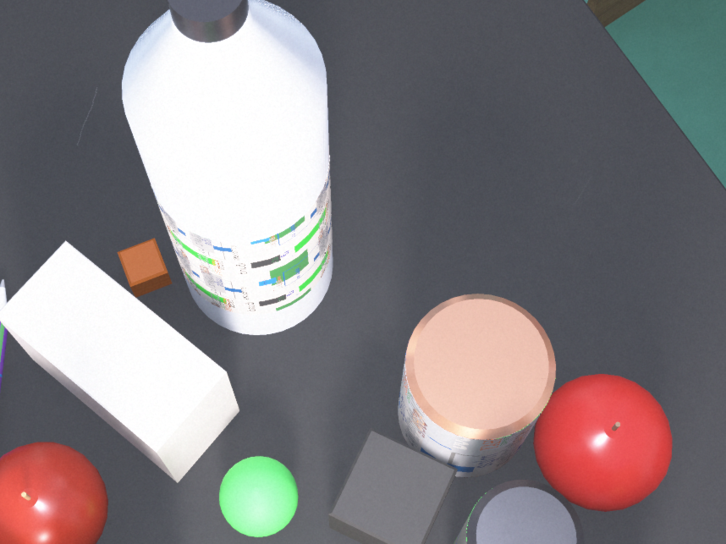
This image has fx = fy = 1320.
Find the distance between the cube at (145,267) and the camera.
29.8 inches
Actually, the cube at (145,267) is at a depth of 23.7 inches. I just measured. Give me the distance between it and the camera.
23.7 inches
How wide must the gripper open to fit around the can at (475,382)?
2.2 inches
